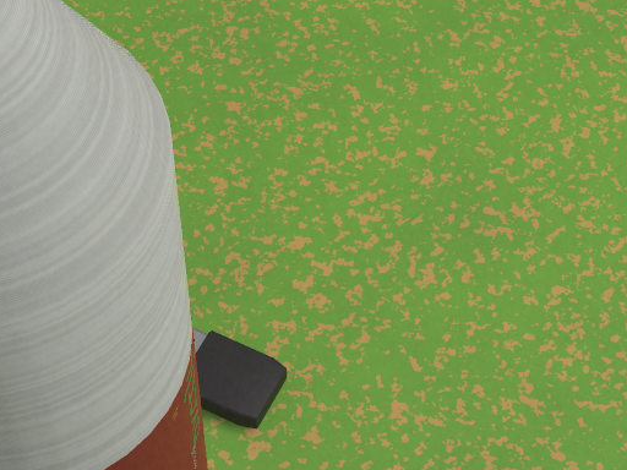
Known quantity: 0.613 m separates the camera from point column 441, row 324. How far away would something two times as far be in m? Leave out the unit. 1.226
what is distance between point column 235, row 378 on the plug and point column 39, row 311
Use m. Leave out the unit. 0.261
